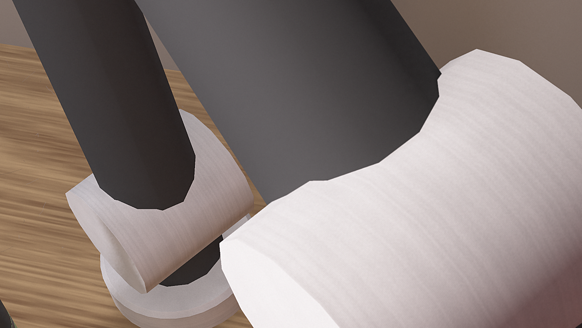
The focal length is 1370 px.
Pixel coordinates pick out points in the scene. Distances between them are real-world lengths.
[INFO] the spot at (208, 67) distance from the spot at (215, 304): 63.6 centimetres
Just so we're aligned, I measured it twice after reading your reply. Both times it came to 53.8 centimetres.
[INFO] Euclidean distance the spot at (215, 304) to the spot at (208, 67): 53.8 centimetres
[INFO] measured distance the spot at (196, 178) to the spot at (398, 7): 19.1 centimetres
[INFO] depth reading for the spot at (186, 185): 85.8 centimetres
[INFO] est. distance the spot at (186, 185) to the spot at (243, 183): 4.1 centimetres
